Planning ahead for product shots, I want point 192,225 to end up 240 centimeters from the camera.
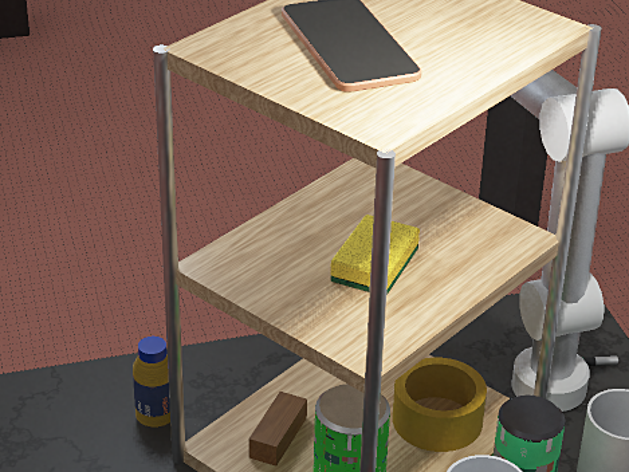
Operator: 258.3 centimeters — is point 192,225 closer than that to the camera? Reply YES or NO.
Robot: NO.
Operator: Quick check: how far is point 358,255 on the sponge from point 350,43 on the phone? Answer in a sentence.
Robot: Measured point to point, point 358,255 on the sponge and point 350,43 on the phone are 21.8 centimeters apart.
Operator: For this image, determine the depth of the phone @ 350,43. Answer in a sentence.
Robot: The phone @ 350,43 sits 126.6 centimeters from the camera.
